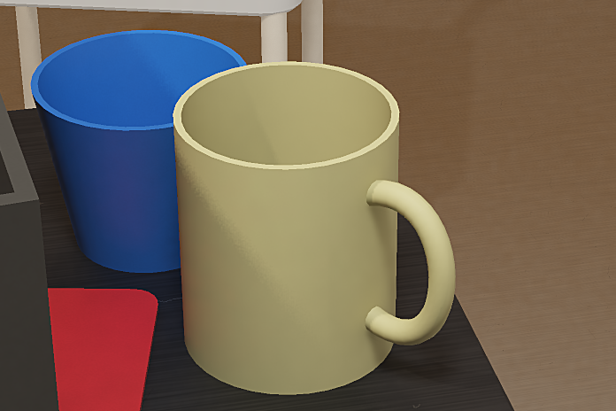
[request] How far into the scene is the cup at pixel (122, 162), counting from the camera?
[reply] Approximately 0.769 meters.
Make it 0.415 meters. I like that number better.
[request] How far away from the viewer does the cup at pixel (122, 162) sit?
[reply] Maybe 0.769 meters.
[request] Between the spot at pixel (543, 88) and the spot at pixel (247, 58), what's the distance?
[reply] Around 0.456 meters.
